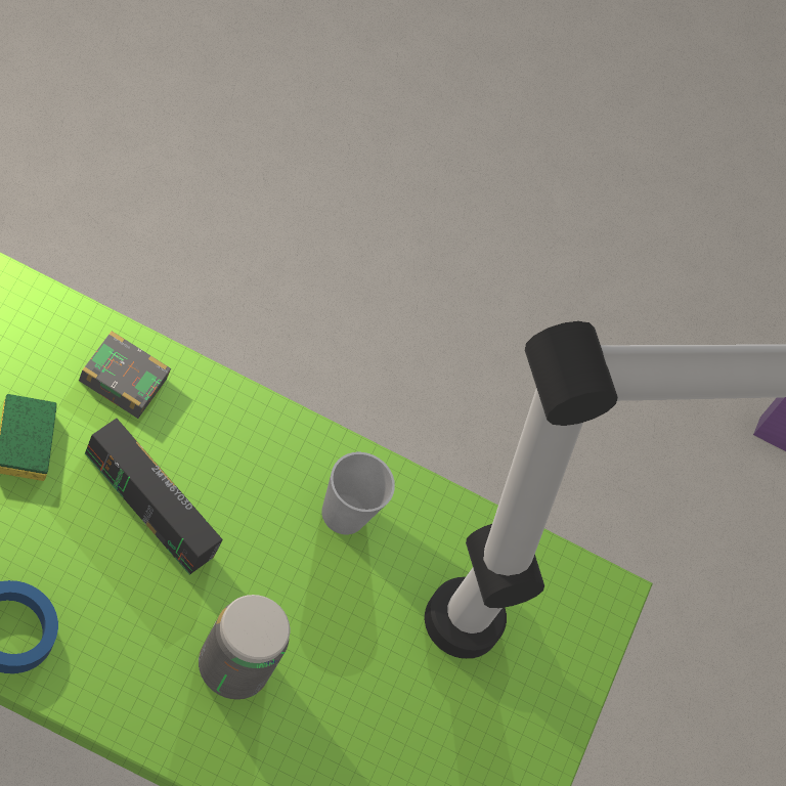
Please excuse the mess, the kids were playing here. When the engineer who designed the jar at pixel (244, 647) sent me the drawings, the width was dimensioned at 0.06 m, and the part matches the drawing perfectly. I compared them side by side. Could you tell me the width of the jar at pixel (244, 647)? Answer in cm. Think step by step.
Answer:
Physical size = 6.0 cm, as given
So the width is 6.0 cm.
